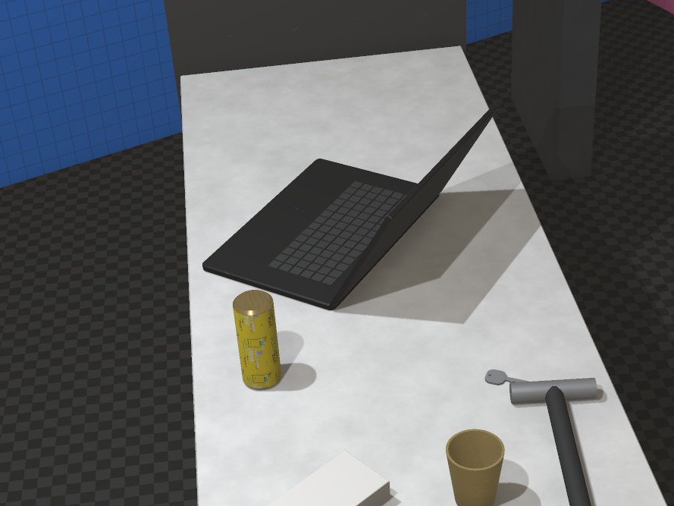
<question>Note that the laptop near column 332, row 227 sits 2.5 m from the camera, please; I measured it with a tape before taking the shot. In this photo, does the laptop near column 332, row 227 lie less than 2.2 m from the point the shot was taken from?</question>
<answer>no</answer>
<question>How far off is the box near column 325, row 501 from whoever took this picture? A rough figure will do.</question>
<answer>It's 1.9 m away.</answer>
